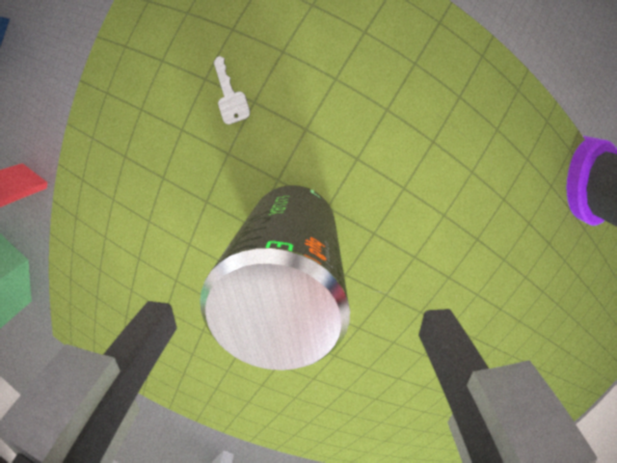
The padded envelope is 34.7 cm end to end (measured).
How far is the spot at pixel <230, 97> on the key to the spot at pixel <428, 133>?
About 15 cm.
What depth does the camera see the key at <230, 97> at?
About 19.4 cm.
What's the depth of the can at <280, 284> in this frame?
About 11.1 cm.
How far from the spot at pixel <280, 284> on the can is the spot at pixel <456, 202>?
About 17.8 cm.
